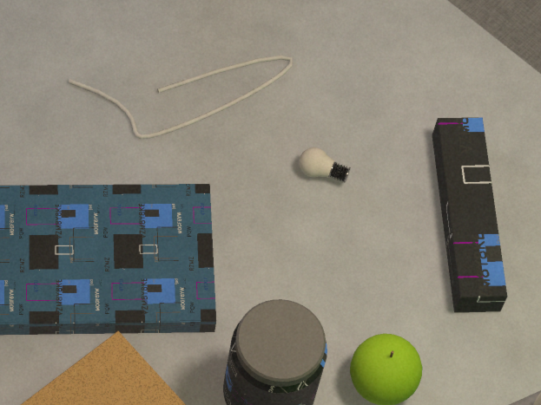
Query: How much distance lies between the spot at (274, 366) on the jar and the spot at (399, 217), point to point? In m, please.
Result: about 0.28 m
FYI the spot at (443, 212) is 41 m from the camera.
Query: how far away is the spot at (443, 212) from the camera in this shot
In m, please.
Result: About 1.93 m, going by the photo. Is 41 m a typo?
